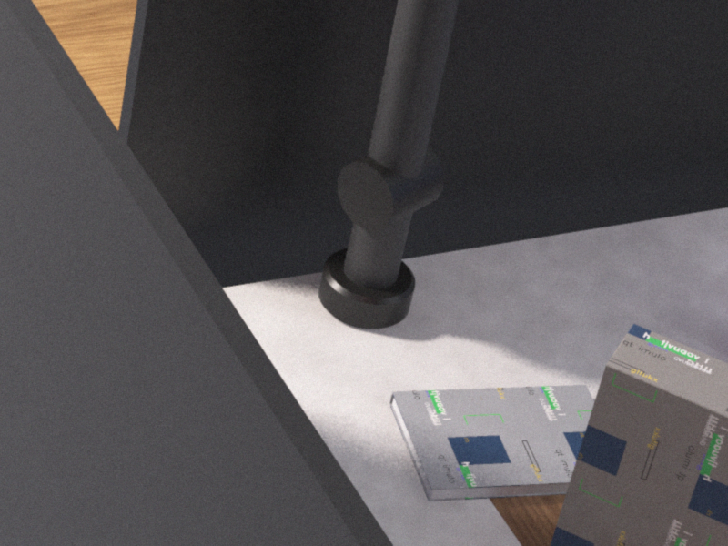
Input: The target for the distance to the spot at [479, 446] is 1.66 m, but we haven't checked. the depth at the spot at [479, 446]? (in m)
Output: 2.06 m
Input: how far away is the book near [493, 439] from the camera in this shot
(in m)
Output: 2.08 m
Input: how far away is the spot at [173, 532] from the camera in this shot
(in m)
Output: 1.72 m
